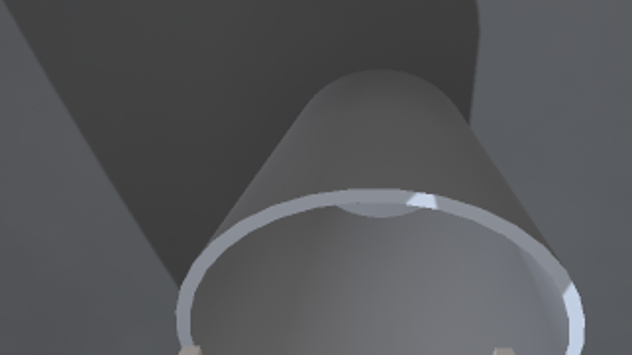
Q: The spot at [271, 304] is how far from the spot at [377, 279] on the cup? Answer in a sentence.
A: The distance is about 0.041 meters.
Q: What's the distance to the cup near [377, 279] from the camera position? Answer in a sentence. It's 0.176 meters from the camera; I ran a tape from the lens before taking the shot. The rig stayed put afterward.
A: It's 0.176 meters away.
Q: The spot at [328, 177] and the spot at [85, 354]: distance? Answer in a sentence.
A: I get 0.23 meters.
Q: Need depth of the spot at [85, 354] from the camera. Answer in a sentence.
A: It's 0.274 meters away.
